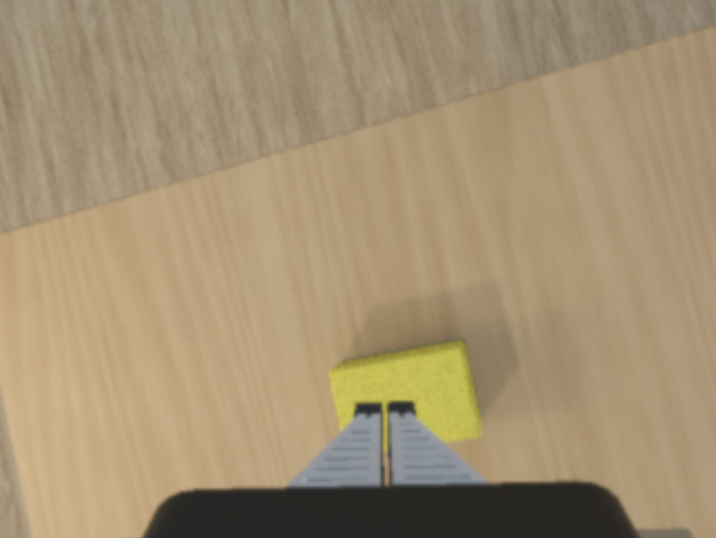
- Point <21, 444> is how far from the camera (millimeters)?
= 519
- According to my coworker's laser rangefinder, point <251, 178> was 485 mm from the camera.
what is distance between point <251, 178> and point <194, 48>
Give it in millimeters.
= 1123
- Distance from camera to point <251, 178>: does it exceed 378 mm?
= yes
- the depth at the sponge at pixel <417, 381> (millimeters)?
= 420
